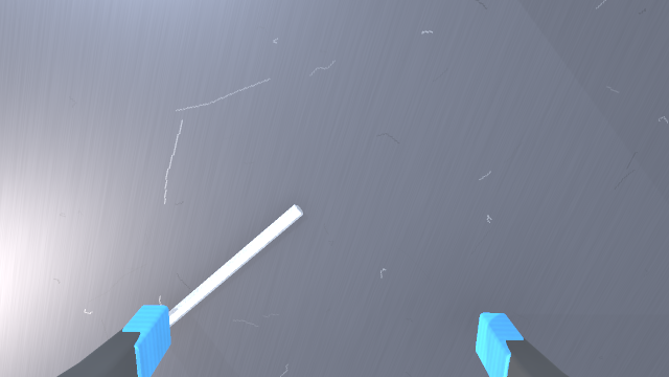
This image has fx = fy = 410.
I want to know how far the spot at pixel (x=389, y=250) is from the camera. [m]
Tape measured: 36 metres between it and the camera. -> Roughly 0.135 metres. The 36 metres figure must have the wrong number or unit.
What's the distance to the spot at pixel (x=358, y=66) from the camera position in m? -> 0.118 metres
